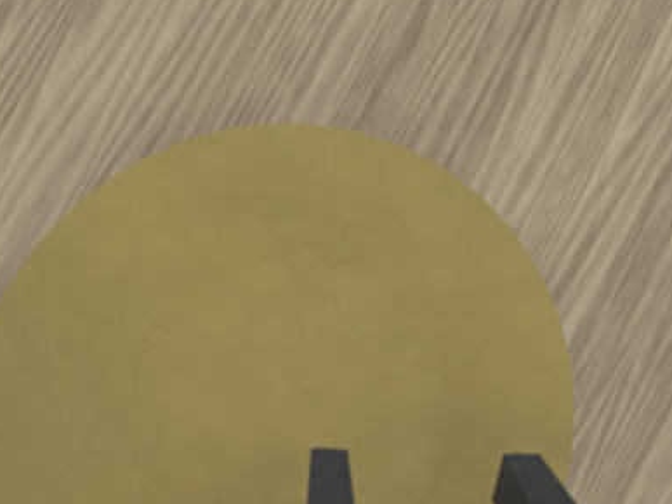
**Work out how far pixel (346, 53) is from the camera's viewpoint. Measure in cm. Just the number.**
14.5

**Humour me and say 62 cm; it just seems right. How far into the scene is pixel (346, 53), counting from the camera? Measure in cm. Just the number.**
14.5

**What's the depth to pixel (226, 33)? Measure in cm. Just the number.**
13.5

